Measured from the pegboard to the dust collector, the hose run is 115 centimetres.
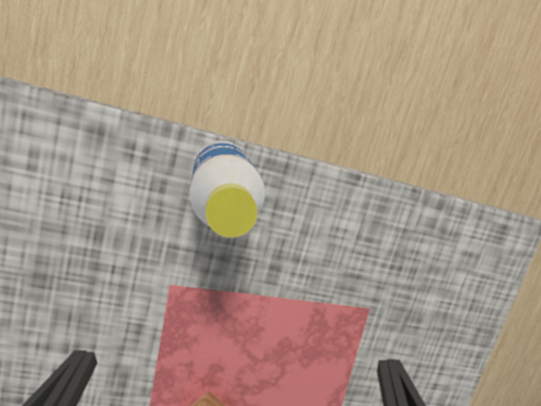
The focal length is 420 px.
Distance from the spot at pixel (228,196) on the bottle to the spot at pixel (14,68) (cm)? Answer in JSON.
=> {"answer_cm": 119.2}
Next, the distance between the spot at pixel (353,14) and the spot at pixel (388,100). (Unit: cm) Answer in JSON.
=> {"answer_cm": 27.8}
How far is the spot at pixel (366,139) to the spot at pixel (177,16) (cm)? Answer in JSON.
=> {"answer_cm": 67}
